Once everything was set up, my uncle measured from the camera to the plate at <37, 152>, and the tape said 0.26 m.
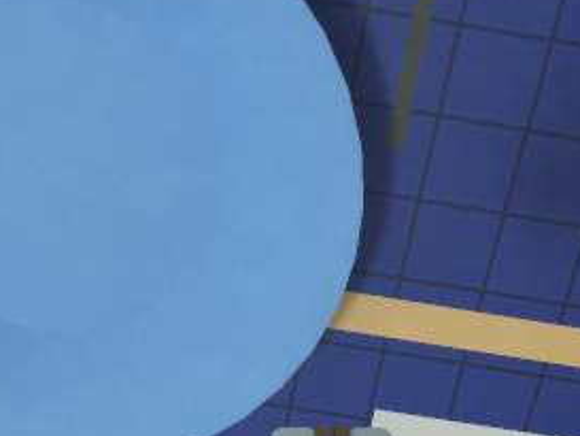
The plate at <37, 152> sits 0.26 m from the camera.
